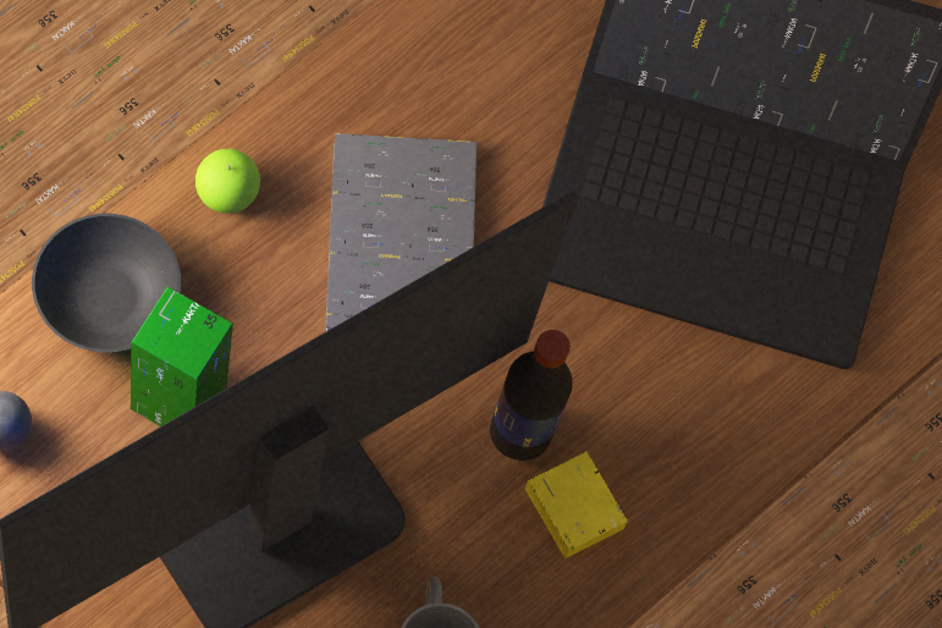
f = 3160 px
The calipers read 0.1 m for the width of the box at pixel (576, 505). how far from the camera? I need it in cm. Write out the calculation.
Real size = 10.0 cm, as given
Edges: (544, 522), (606, 486)
Apparent size = √((606 − 544)² + (522 − 486)²) = 72 px
Depth = focal length × real size / apparent size = 3160 × 10.0 / 72 = 438.9 cm
